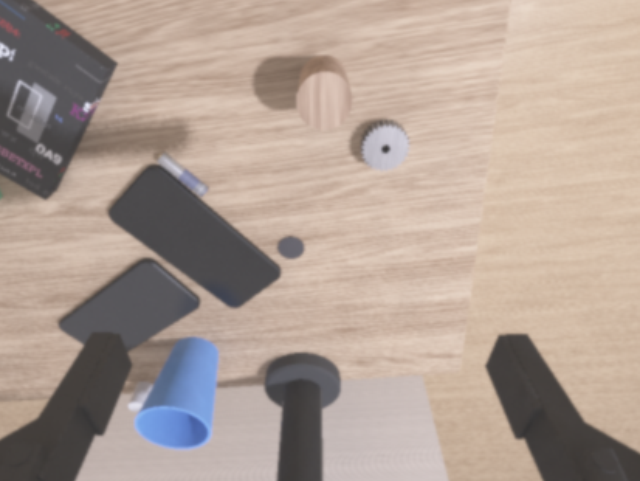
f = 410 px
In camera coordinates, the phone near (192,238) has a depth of 14 in.
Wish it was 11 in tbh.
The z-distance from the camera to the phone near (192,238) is 14 in.
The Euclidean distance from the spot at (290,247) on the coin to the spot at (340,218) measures 2 in.
